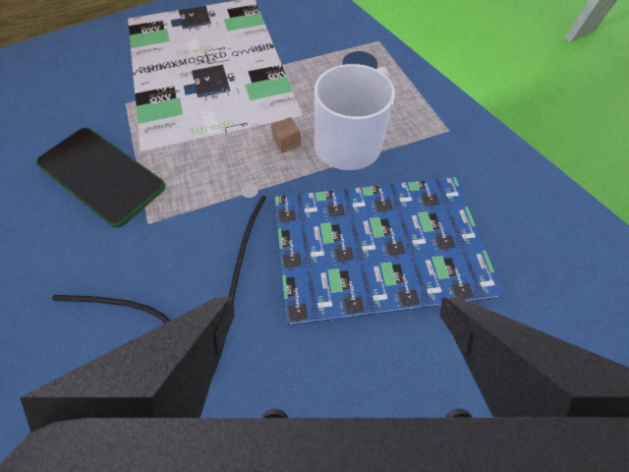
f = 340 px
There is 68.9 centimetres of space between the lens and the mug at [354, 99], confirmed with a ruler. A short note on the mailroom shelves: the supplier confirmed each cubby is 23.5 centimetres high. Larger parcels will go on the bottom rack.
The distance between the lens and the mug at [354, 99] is 68.9 centimetres.
